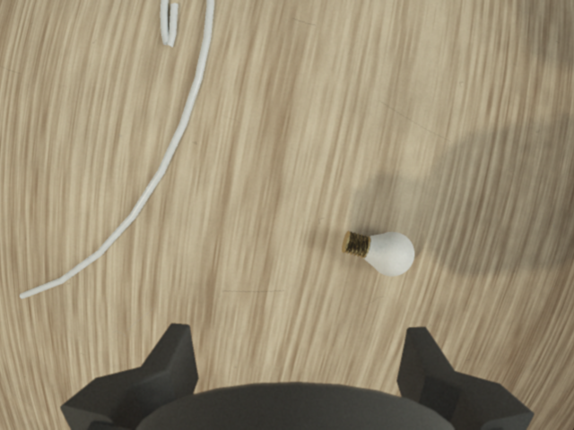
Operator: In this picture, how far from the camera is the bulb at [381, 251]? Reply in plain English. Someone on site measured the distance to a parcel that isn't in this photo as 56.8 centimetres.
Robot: I'd estimate 20.4 centimetres.
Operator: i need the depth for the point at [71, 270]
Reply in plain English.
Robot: That's 23.6 centimetres.
